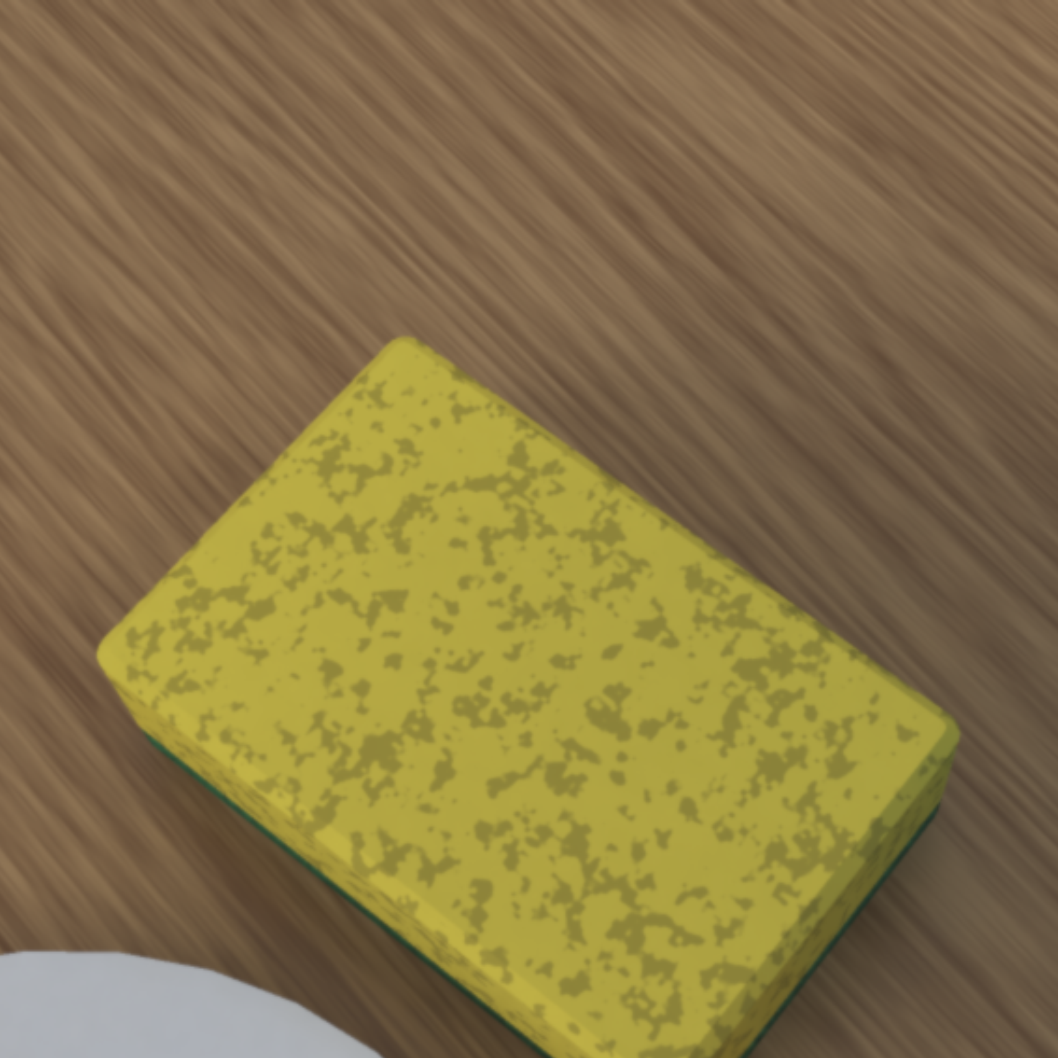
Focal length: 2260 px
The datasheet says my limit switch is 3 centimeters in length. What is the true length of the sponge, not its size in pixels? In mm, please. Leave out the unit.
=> 100
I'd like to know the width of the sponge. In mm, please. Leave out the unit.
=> 67
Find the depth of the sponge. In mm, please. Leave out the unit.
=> 293
